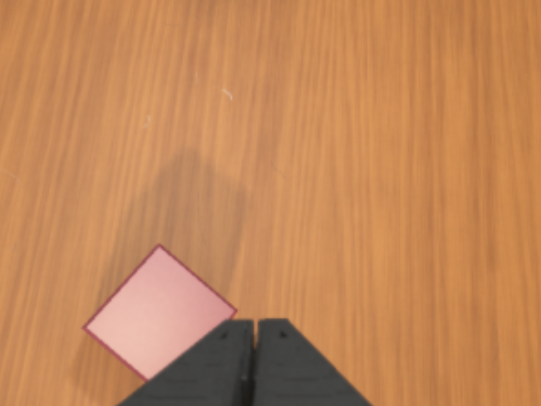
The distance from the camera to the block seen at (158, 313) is 214 mm.
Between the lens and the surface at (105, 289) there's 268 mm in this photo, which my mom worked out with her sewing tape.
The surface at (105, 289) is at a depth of 268 mm.
